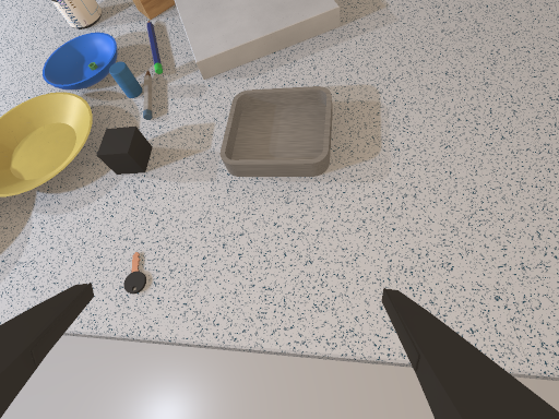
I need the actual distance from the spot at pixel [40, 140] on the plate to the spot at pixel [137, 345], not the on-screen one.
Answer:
98.1 centimetres
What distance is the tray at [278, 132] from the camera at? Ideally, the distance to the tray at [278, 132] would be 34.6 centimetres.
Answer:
35.1 centimetres
